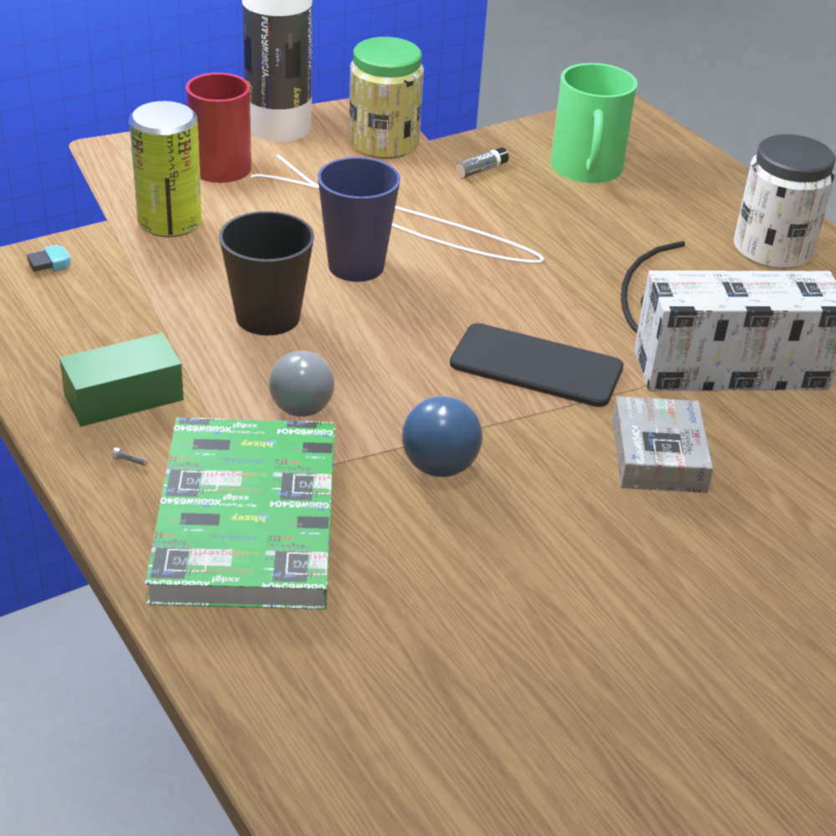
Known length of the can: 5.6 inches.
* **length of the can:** 5.6 inches
